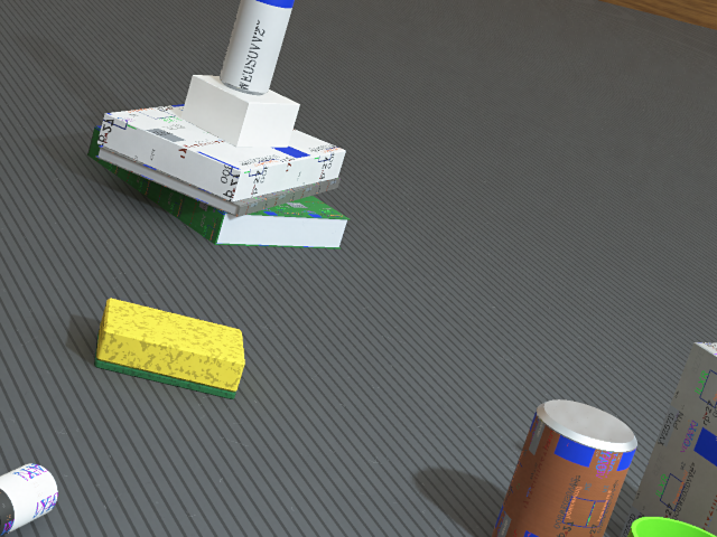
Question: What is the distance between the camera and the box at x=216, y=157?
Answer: About 1.7 m

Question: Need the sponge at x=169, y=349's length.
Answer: About 0.11 m

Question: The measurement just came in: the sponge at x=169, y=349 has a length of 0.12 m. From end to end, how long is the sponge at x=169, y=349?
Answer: 0.12 m

